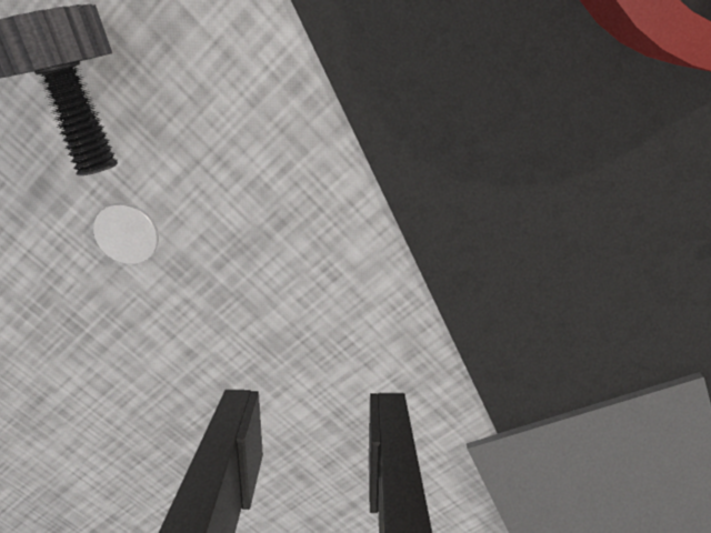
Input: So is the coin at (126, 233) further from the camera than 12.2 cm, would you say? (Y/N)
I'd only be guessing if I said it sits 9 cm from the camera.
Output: Y
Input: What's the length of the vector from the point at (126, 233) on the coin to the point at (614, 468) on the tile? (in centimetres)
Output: It's about 19.1 cm.
